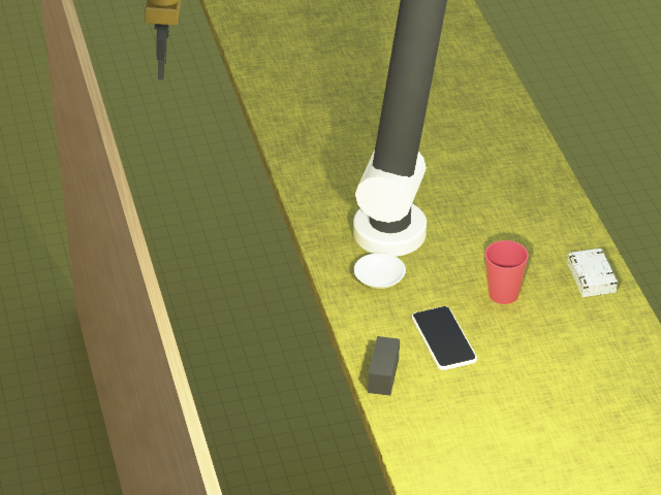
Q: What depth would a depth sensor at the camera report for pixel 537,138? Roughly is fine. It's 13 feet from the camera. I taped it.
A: 13 feet.
